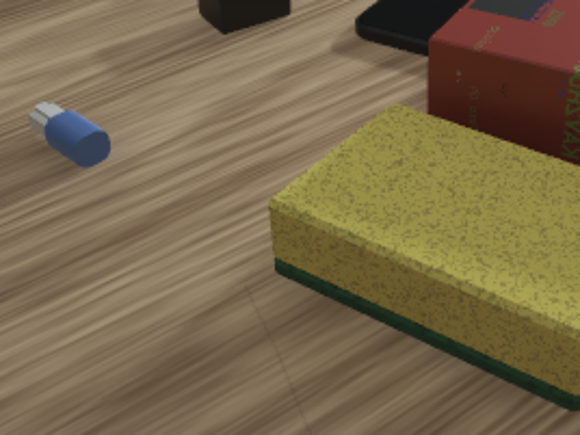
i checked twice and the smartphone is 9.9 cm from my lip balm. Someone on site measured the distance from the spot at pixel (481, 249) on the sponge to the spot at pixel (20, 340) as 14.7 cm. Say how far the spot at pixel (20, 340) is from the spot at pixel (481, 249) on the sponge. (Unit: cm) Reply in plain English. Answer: 14.7 cm
